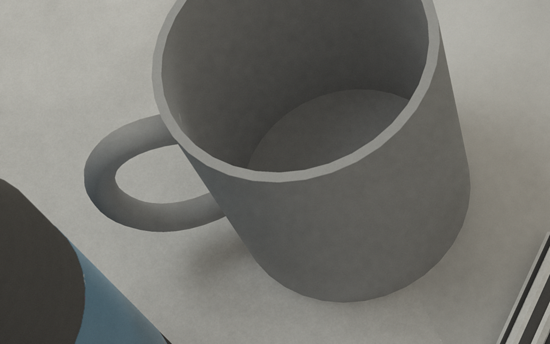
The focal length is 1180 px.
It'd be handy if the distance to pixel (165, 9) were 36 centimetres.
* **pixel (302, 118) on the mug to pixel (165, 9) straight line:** 8 centimetres
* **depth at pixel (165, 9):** 48 centimetres
